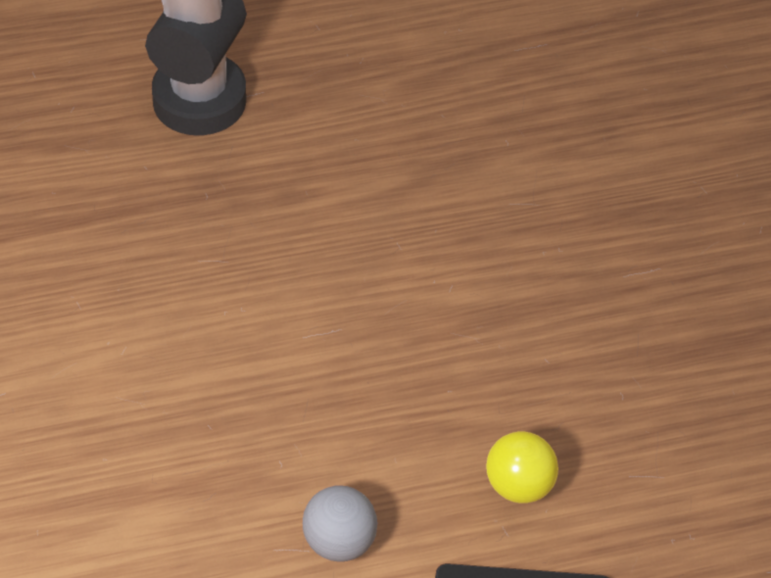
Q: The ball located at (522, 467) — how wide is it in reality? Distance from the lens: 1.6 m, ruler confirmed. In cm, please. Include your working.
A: Depth ≈ 160.0 cm (given)
Edge pixels: (496, 441), (547, 492)
Apparent span = sqrt((547 - 496)^2 + (492 - 441)^2) = 72 px
Focal length ≈ 1580 px
Real span = depth * apparent span / focal length = 160.0 * 72 / 1580 = 7.3 cm
